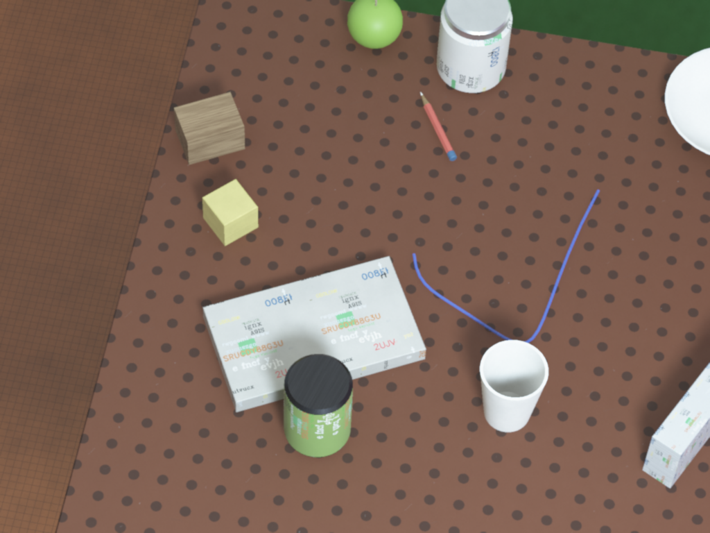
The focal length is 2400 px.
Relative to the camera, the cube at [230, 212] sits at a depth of 2.7 m.
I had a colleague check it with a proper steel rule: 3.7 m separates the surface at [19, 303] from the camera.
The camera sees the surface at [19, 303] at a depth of 3.7 m.
